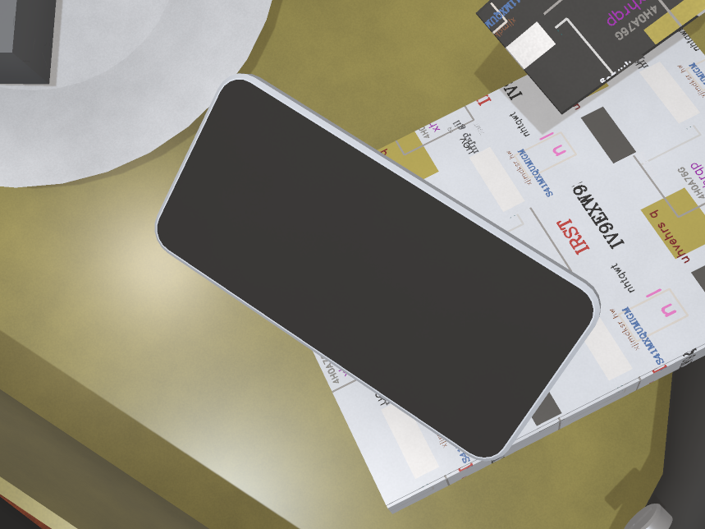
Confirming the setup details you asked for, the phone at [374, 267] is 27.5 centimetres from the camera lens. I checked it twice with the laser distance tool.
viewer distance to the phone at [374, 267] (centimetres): 27.5
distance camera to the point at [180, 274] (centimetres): 35.6
